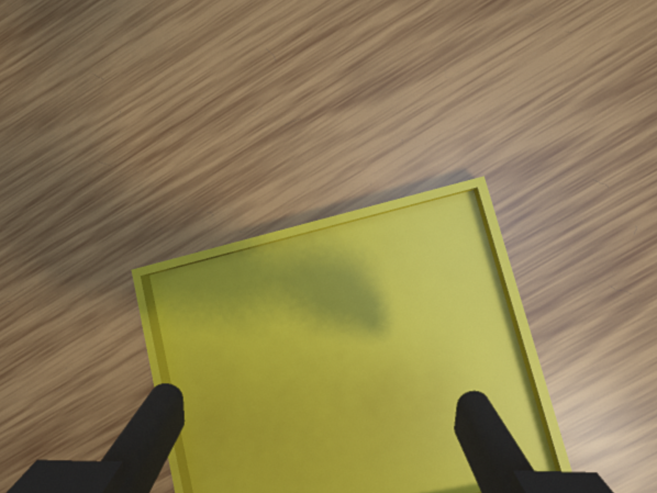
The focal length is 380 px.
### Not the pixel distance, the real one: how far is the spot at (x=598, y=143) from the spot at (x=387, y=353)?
about 15.4 cm

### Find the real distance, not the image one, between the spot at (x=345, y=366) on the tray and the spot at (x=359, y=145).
about 12 cm

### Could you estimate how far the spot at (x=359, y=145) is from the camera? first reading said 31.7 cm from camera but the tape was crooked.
about 21.1 cm

